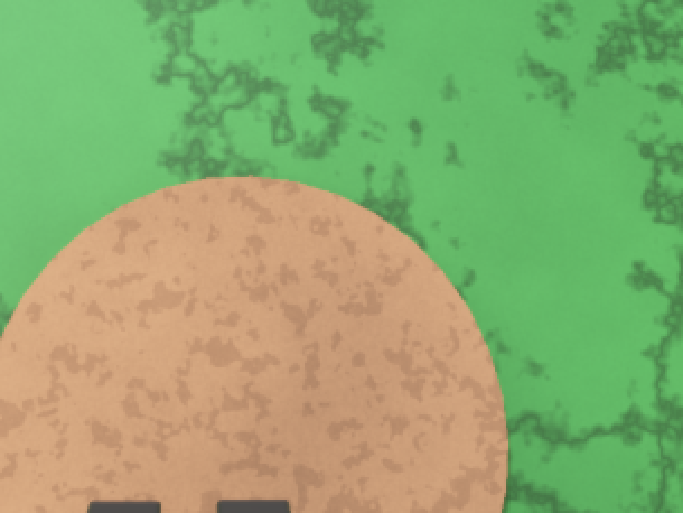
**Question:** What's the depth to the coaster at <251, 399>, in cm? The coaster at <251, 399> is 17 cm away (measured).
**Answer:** Using the given value, 17 centimetres.

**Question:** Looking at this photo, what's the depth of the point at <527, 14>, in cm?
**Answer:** The camera is 19.3 centimetres from the point at <527, 14>.

